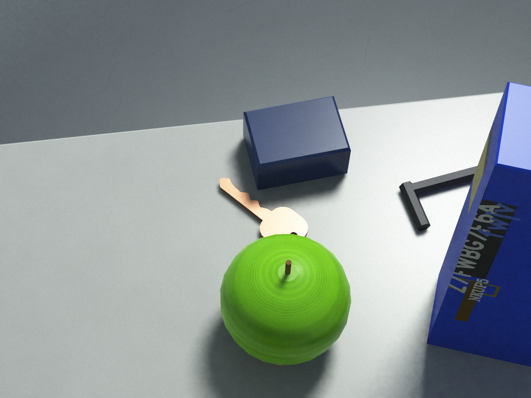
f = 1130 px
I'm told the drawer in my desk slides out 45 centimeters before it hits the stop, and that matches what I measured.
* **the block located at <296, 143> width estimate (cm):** 5.1
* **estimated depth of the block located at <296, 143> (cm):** 57.3
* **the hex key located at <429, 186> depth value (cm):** 58.5
